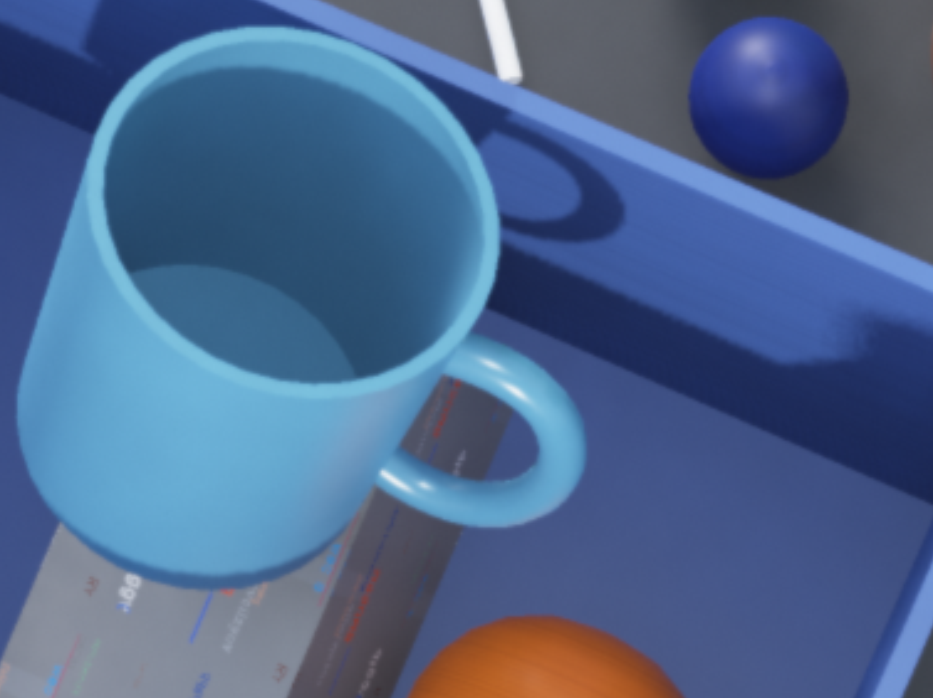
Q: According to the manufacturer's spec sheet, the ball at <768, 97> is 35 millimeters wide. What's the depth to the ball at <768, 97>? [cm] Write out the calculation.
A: True span = 3.5 cm, as given
Edge pixels: (689, 99), (847, 99)
Span in pixels = 847 - 689 = 158 px
Focal length ≈ 2800 px
Depth = focal length · true span / span in pixels = 2800 · 3.5 / 158 = 62.0 cm
